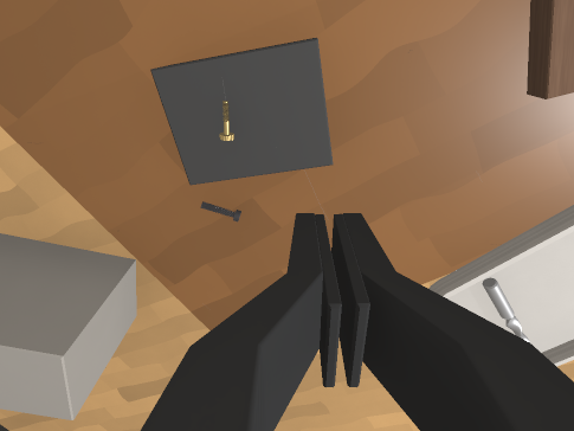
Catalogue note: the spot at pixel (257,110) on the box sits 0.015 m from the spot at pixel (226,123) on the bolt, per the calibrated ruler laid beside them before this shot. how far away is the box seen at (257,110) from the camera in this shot 0.14 m from the camera.
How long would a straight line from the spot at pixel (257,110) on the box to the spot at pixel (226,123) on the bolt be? I'll go with the given 0.015 m.
